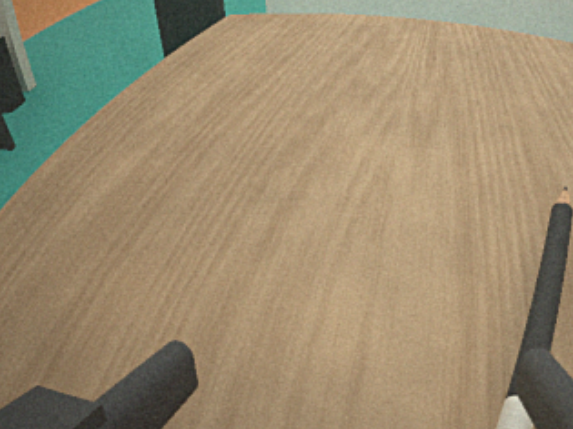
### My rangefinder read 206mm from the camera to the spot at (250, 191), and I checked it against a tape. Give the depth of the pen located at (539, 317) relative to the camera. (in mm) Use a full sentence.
The distance between the lens and the pen located at (539, 317) is 118mm.

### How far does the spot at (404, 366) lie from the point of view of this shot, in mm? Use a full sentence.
The spot at (404, 366) has a depth from the camera of 126mm.

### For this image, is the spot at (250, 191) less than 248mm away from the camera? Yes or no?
yes

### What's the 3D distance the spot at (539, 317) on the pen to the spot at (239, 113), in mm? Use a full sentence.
The spot at (539, 317) on the pen and the spot at (239, 113) are 217mm apart.

